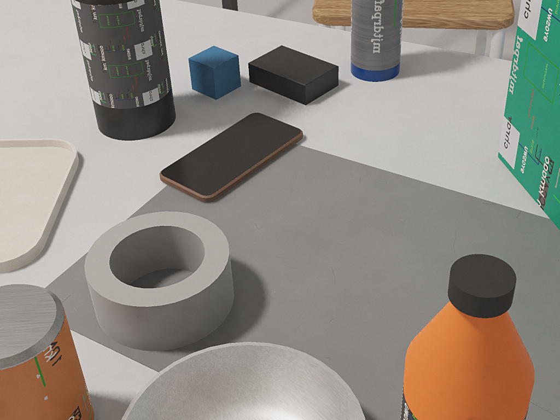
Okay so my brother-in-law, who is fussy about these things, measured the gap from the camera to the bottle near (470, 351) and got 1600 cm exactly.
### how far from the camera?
I think there's been a mix-up: it looks like 37.3 cm, not 1600 cm.

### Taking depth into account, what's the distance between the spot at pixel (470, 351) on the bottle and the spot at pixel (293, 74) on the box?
Approx. 58.2 cm.

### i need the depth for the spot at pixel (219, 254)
Approx. 62.7 cm.

